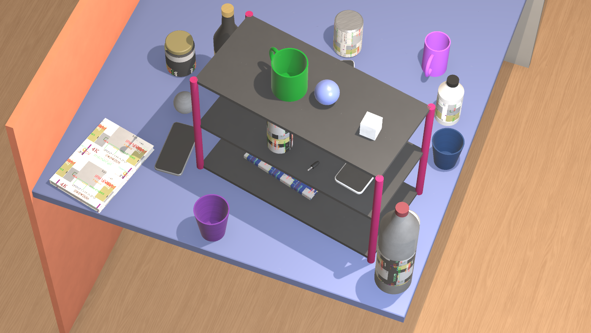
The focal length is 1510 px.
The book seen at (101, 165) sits 3.67 metres from the camera.
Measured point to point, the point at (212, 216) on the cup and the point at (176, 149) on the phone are 0.22 metres apart.
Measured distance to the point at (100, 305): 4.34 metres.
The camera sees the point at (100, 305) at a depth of 4.34 metres.
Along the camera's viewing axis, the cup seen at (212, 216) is 3.6 metres out.
